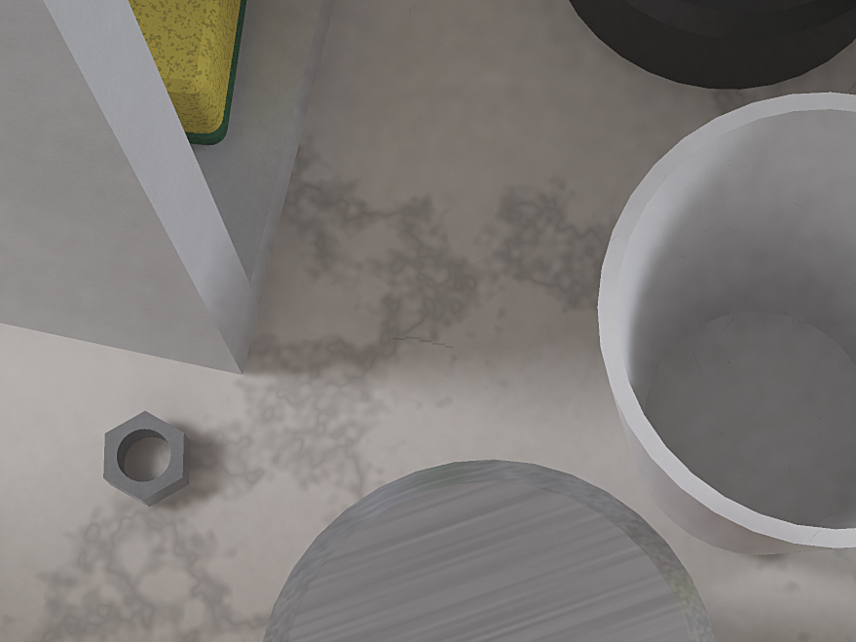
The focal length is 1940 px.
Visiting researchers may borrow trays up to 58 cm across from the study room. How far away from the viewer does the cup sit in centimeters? Around 40.6 cm.
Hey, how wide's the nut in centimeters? Around 1.9 cm.
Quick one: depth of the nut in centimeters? Around 39.7 cm.
